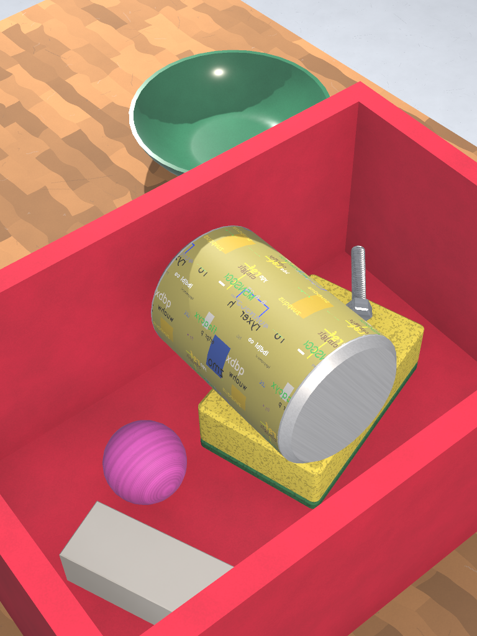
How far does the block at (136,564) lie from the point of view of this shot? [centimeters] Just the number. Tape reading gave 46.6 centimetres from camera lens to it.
46.6
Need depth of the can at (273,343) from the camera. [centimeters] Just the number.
45.3
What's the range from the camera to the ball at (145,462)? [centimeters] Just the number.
48.8
